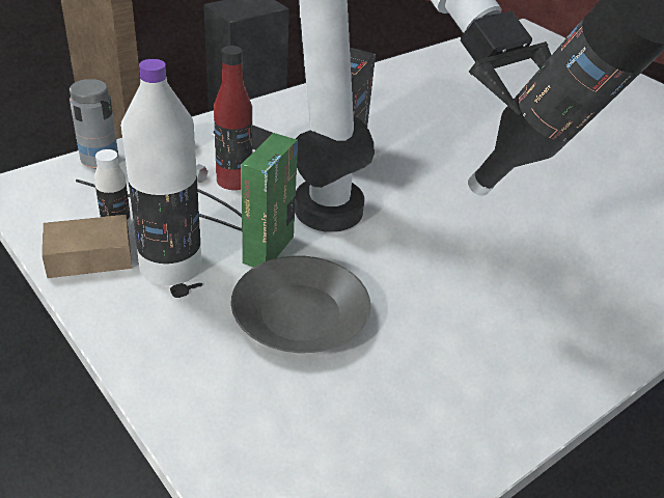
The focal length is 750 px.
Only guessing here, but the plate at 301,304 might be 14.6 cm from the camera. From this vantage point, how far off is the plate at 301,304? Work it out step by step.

Real size: about 18.4 cm
Opposite edges: (231, 304), (369, 304)
Apparent size = 369 - 231 = 138 px
Depth = focal length * real size / apparent size = 750 * 18.4 / 138 = 100.0 cm
